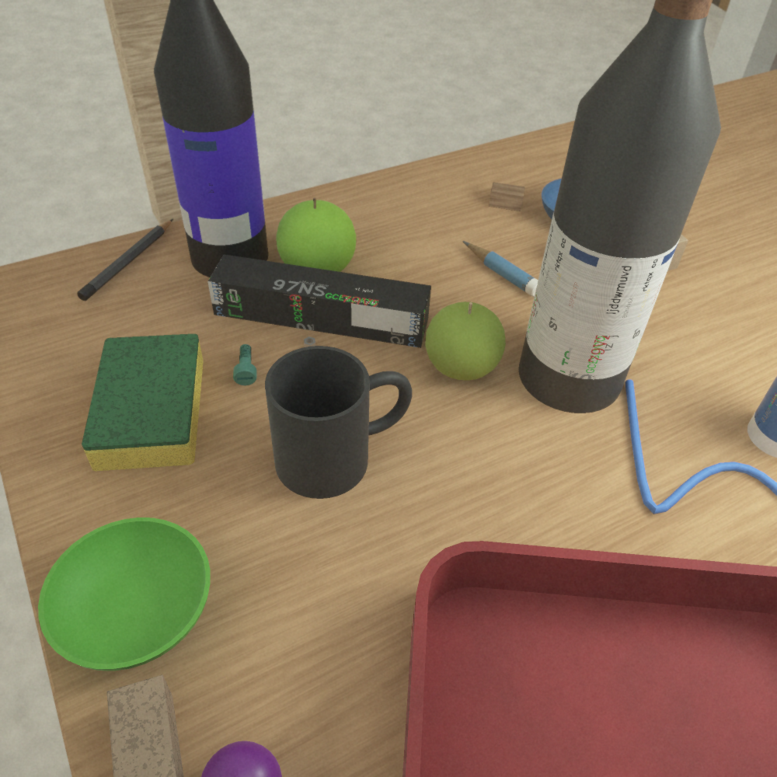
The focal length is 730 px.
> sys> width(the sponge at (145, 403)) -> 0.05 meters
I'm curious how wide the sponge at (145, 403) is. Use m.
0.05 meters
